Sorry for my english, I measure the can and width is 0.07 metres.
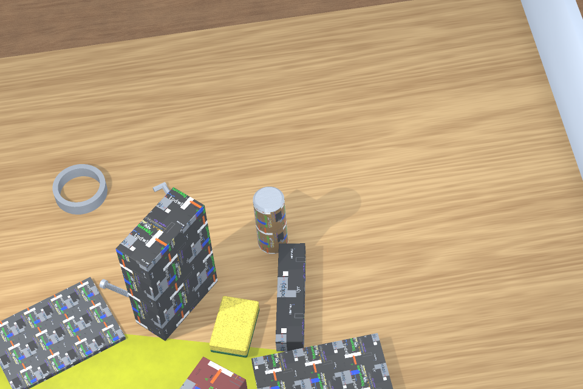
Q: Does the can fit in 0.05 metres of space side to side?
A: No
